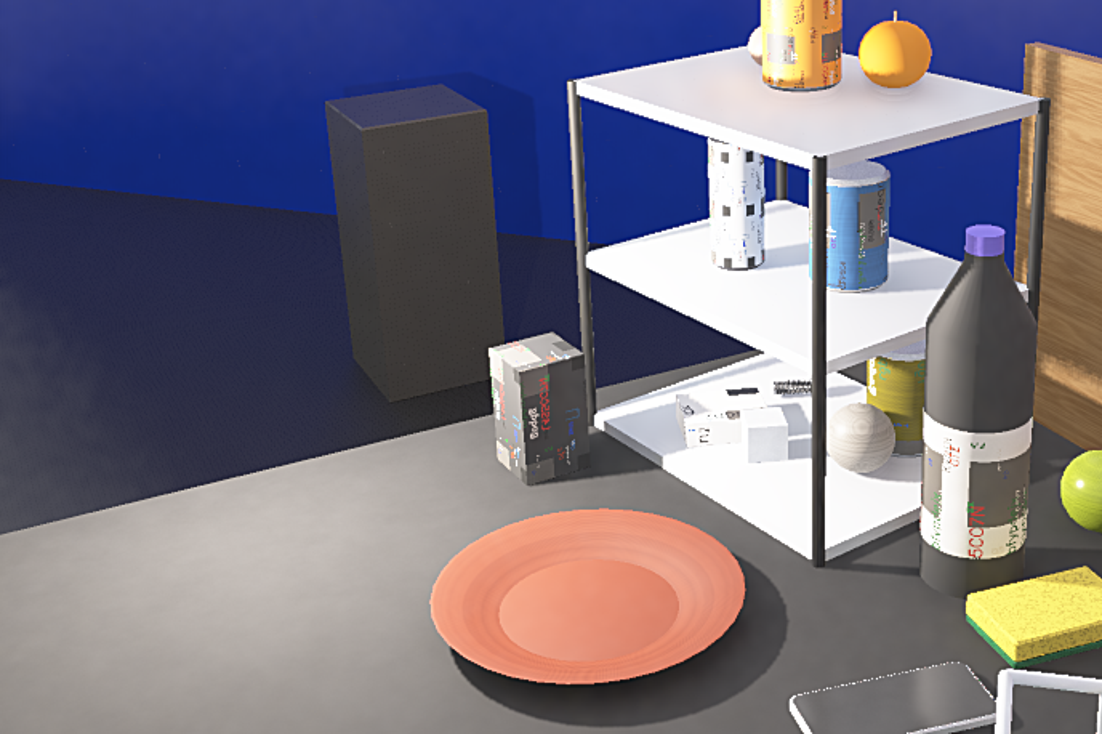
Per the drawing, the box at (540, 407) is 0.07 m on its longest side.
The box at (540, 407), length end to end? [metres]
0.07

